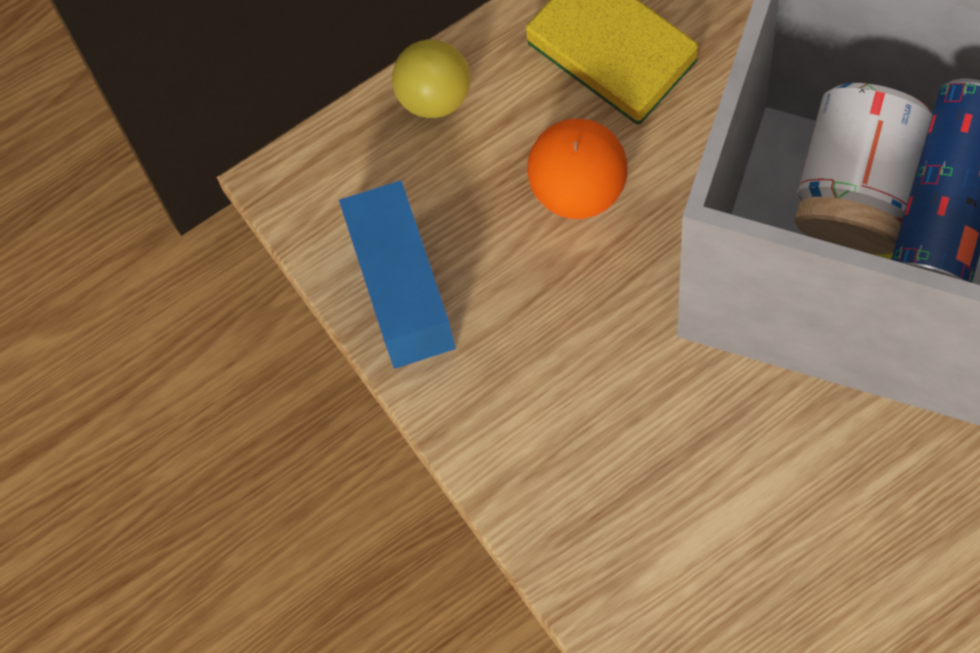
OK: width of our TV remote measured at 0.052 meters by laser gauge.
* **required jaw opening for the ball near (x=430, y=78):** 0.06 meters.
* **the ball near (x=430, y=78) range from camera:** 1.5 meters.
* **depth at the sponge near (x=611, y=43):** 1.54 meters.
